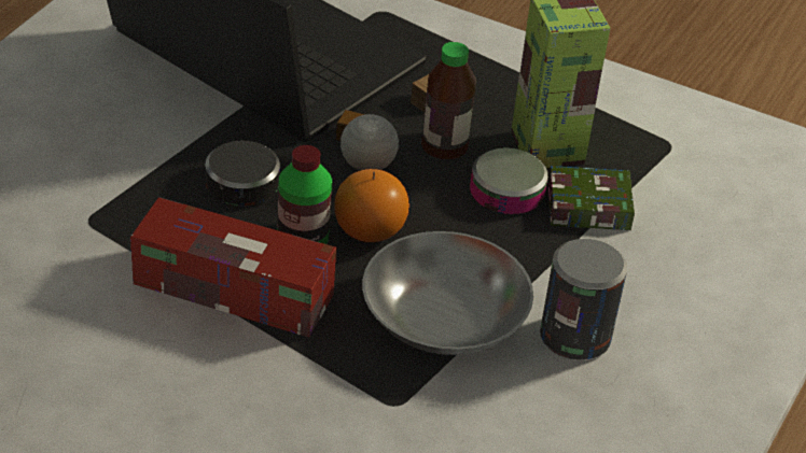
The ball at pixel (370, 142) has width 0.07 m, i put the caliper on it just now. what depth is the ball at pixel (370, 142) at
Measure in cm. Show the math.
Physical size ~ 7.0 cm (your figure)
Edge pixels: (340, 143), (397, 140)
Apparent size = sqrt((397 - 340)**2 + (143 - 140)**2) = 57 px
Focal length ~ 1650 px
Depth = focal length * physical size / apparent size = 1650 * 7.0 / 57 = 202.6 cm
